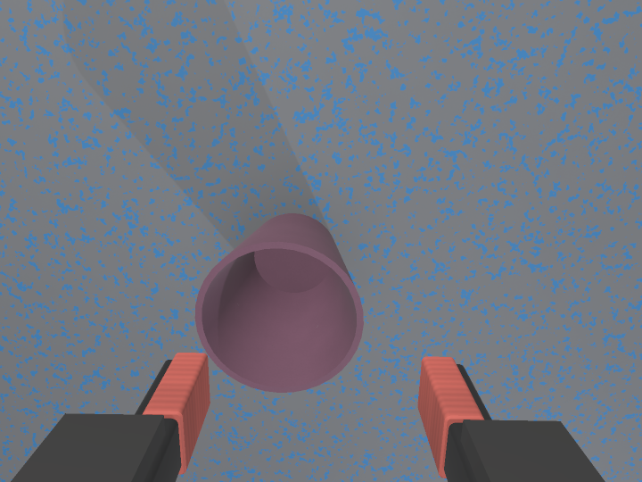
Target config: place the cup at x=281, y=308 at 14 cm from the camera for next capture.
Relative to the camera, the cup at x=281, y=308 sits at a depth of 28.2 cm.
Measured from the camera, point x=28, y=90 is 26.6 cm away.
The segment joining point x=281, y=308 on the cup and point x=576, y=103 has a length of 19.7 cm.
